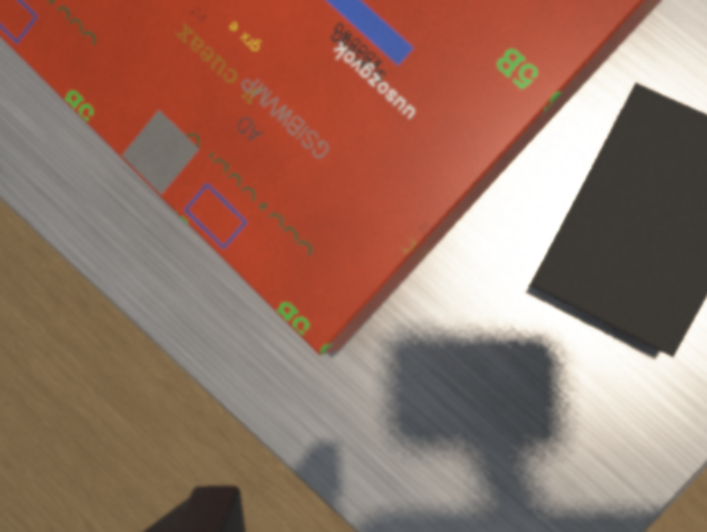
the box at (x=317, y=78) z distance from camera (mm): 200
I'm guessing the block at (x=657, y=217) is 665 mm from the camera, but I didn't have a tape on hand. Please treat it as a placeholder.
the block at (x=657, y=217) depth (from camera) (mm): 174
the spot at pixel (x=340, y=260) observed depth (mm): 196
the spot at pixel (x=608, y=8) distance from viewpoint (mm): 179
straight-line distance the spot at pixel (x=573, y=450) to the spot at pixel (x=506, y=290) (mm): 51
